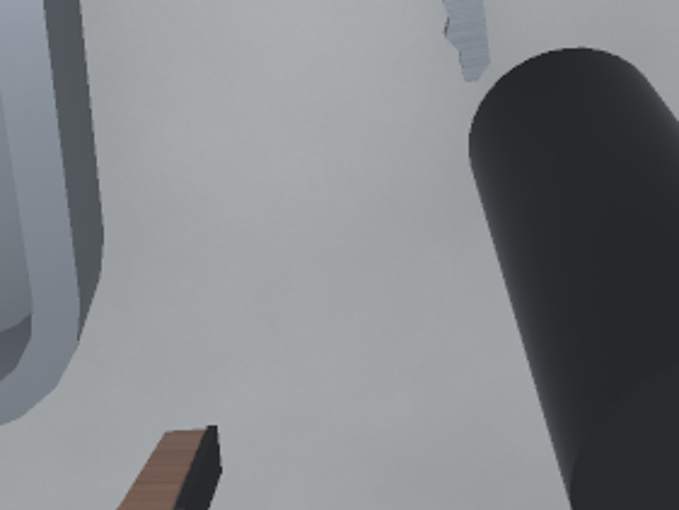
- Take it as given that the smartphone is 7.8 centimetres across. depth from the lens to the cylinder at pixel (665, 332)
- about 10.6 centimetres
